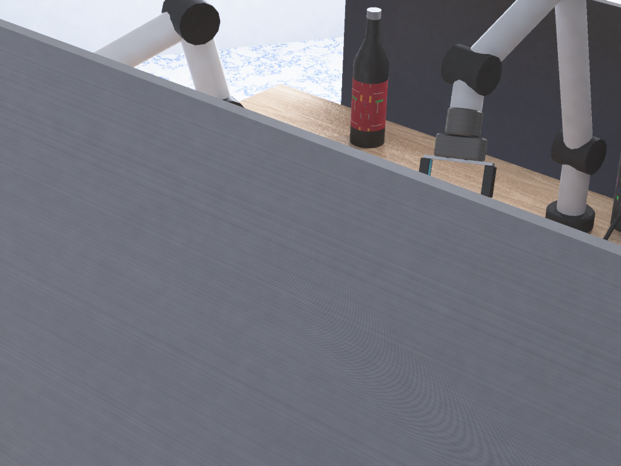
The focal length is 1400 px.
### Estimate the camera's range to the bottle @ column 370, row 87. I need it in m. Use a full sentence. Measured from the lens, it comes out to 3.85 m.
The bottle @ column 370, row 87 has a depth from the camera of 3.85 m.

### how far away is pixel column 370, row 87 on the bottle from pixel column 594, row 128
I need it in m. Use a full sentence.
The straight-line distance between pixel column 370, row 87 on the bottle and pixel column 594, row 128 is 0.7 m.

